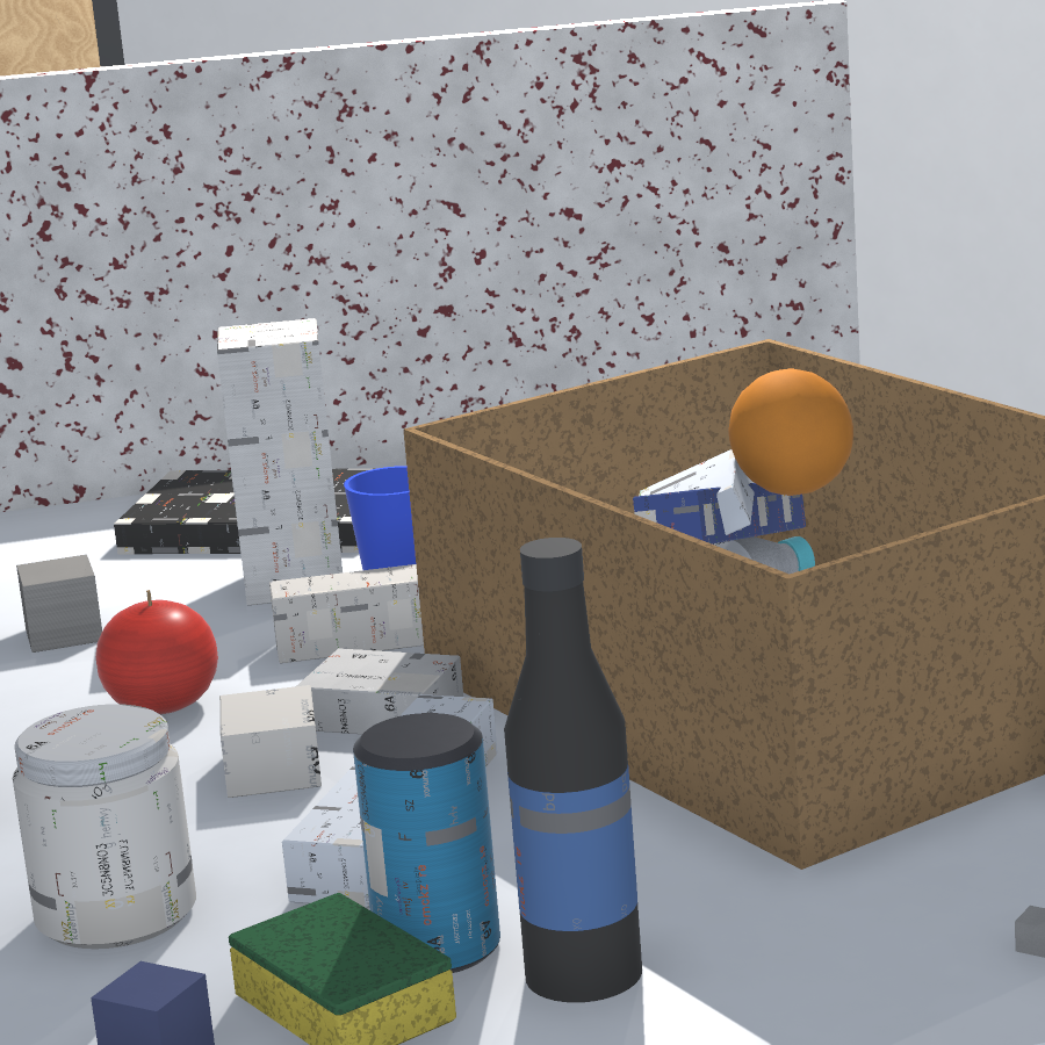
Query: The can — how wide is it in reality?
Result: 0.06 m wide.
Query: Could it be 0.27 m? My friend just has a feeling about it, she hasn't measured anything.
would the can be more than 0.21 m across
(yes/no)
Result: No
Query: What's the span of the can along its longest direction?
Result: It measures roughly 0.12 m.
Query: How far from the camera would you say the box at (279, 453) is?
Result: Somewhere near 1.86 m.
